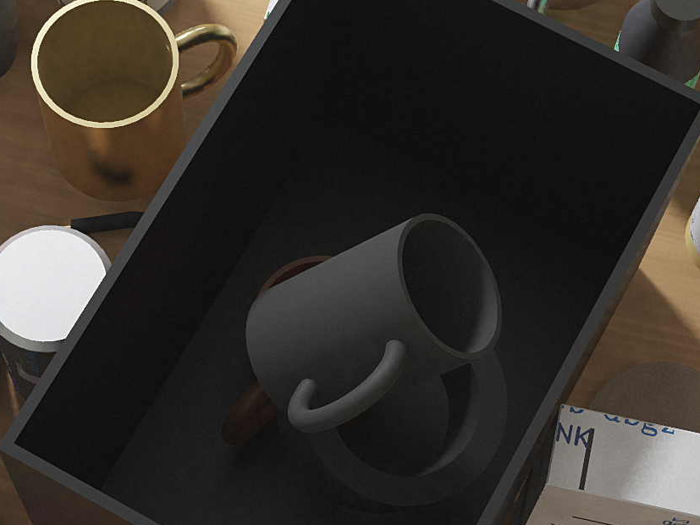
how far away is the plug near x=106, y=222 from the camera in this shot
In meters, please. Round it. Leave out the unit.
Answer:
1.16
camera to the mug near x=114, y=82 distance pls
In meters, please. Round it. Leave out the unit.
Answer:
1.19
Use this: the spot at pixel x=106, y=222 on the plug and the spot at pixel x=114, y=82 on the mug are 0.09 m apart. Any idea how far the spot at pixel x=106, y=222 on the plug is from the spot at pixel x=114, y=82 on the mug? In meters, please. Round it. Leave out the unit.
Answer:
0.09
